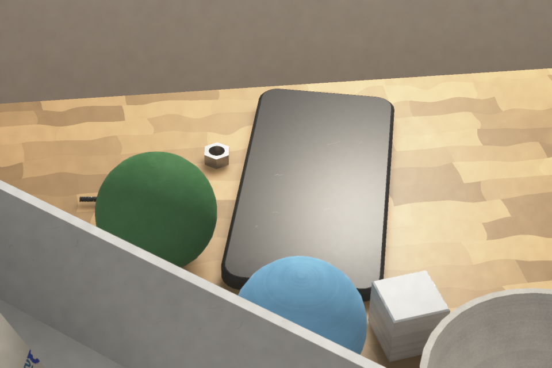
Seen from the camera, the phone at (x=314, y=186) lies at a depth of 22.5 in.
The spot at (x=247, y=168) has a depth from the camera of 22.9 in.
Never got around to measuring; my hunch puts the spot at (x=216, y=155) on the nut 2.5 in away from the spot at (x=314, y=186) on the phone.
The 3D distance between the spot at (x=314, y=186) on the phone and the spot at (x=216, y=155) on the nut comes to 2.4 in.
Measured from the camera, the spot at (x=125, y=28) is 36.9 in away.
